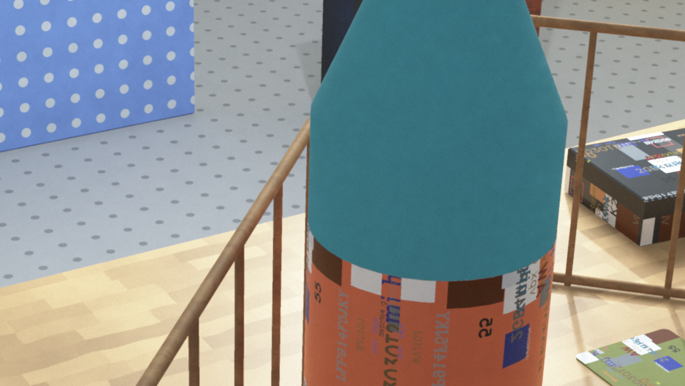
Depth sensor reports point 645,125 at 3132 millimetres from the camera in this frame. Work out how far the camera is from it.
3132 millimetres
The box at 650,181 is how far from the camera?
About 812 millimetres
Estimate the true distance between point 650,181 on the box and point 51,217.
About 1980 millimetres
